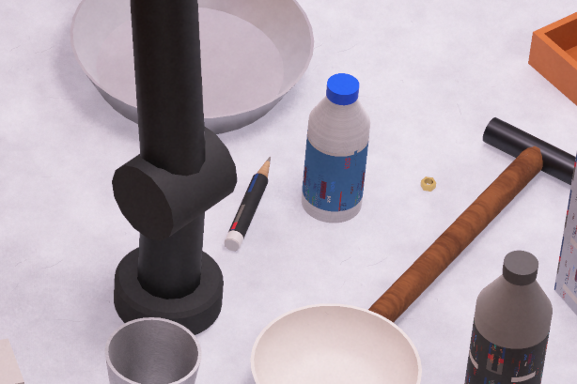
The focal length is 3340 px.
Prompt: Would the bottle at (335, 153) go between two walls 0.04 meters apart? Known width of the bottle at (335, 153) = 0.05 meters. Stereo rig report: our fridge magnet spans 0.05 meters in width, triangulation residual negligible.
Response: No

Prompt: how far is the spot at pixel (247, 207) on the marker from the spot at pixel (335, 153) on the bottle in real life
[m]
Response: 0.1

